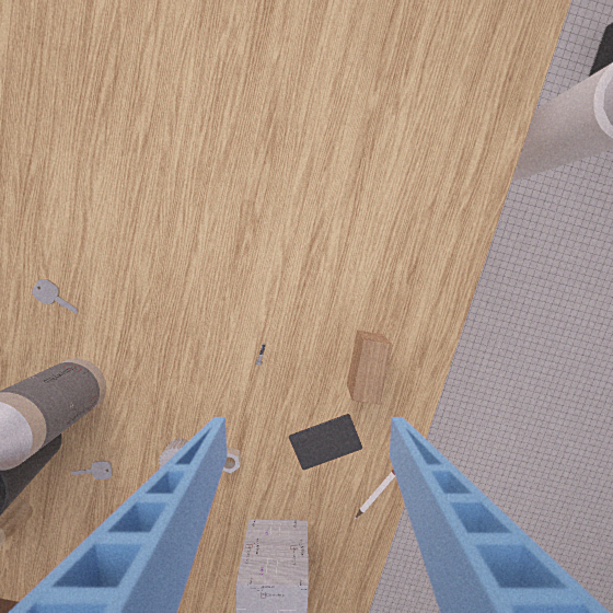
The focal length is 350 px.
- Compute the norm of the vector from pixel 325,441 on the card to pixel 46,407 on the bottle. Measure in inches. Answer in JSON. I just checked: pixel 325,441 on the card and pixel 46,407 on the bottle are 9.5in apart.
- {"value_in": 9.5}
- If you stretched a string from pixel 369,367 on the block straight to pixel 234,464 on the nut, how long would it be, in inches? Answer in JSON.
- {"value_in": 6.7}
